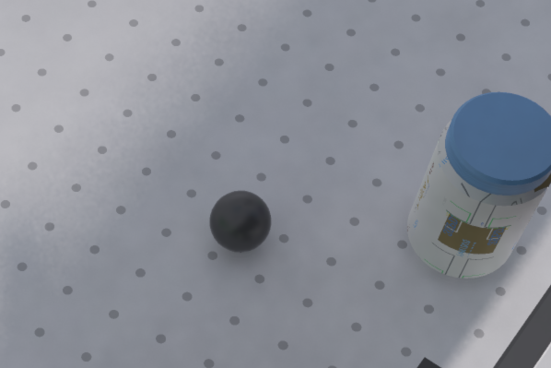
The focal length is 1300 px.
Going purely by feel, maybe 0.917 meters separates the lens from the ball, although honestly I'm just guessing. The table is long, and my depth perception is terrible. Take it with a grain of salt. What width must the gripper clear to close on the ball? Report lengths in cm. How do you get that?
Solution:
Depth: about 82.5 cm
Opposite edges: (211, 211), (269, 230)
Size in pixels = sqrt((269 - 211)^2 + (230 - 211)^2) = 61 px
Physical size = depth * size in pixels / focal length = 82.5 * 61 / 1300 = 3.9 cm
